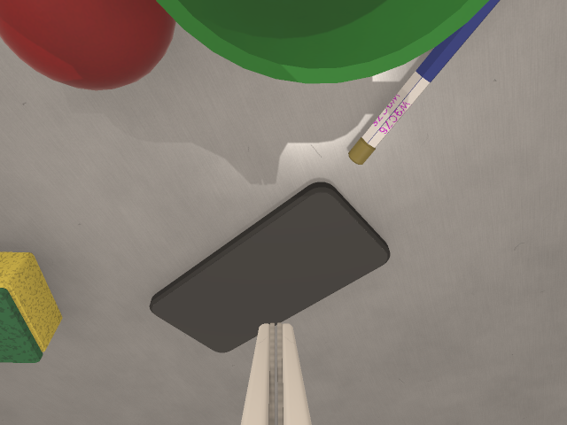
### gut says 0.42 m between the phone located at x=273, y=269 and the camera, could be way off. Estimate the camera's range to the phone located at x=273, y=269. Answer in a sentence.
The depth is 0.23 m.

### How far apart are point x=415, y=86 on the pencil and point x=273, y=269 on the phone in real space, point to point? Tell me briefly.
approx 0.12 m

